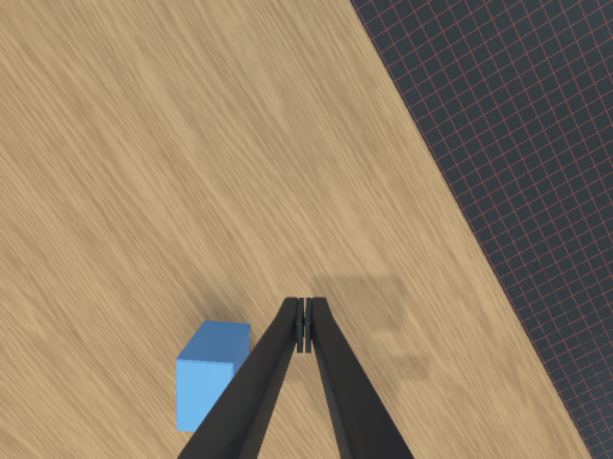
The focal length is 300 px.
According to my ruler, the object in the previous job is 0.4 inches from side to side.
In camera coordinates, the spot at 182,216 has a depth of 8.4 inches.
